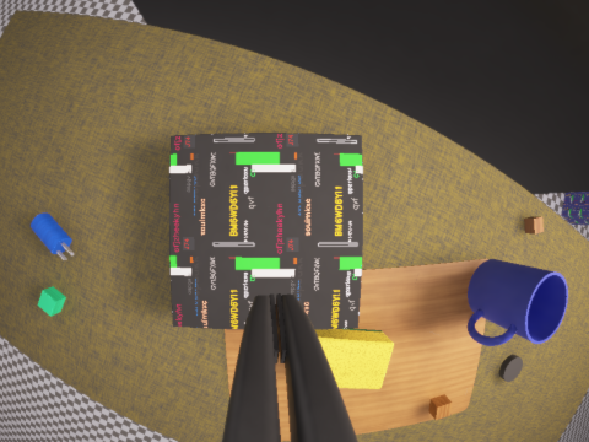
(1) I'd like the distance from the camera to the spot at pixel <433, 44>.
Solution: It's about 47 cm away.
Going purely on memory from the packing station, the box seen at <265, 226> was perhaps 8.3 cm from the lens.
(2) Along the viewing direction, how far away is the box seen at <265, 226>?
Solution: Roughly 28.2 cm from the viewpoint.
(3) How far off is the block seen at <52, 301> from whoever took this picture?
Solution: That's 28.7 cm.
